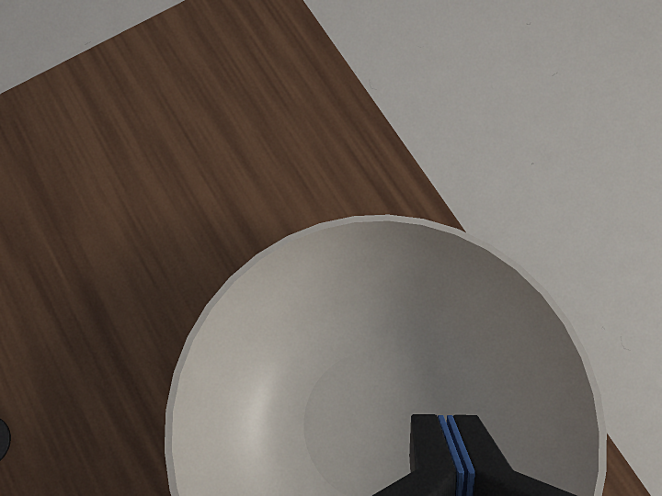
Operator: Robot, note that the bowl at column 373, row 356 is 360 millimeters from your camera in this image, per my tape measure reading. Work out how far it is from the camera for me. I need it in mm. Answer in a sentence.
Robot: The bowl at column 373, row 356 sits 360 millimeters from the camera.
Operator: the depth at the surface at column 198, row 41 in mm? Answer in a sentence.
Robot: The scene depth at the surface at column 198, row 41 is 428 millimeters.
